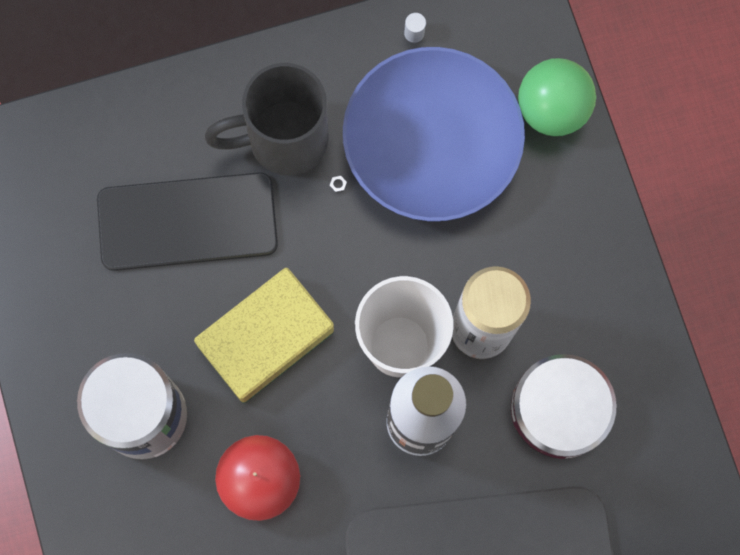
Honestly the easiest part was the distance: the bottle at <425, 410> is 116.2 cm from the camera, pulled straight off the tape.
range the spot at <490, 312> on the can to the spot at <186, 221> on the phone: 33.7 cm
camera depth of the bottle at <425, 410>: 116.2 cm
